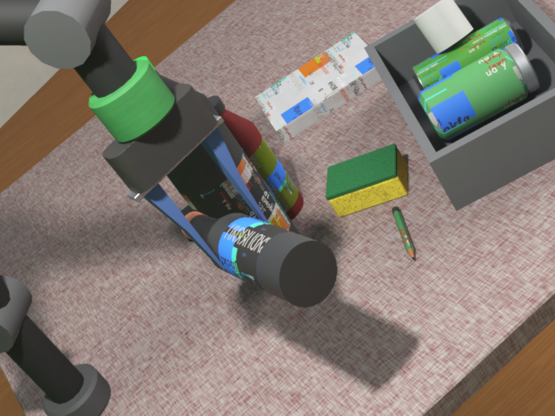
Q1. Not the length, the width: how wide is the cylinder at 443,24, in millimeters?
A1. Close to 52 mm.

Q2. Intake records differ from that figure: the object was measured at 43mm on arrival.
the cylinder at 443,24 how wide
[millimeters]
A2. I'll go with the given 43 mm.

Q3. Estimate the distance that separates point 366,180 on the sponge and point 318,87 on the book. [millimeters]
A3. Straight line: 230 mm.

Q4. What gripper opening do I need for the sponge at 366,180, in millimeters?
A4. 53 mm wide.

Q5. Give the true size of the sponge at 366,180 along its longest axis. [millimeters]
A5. It's 83 mm long.

